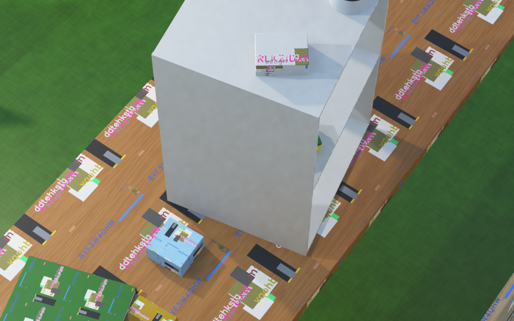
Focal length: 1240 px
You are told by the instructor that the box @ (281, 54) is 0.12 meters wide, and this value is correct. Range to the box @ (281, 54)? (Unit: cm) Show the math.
Actual size = 12.0 cm (given)
Opposite edges: (255, 54), (308, 53)
Size in the image = sqrt((308 - 255)^2 + (54 - 53)^2) = 53 px
Depth = focal length * actual size / size in the image = 1240 * 12.0 / 53 = 280.8 cm
